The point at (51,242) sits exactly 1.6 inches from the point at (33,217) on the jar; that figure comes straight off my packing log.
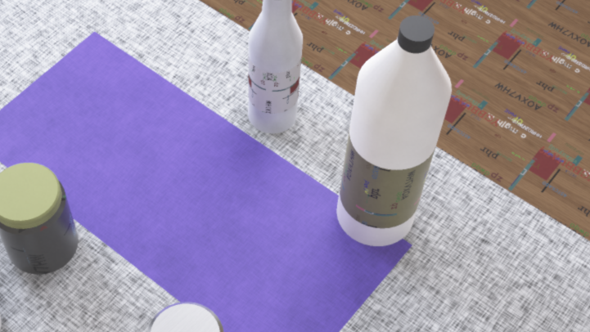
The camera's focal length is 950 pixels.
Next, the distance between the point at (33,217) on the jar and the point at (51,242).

1.6 inches.

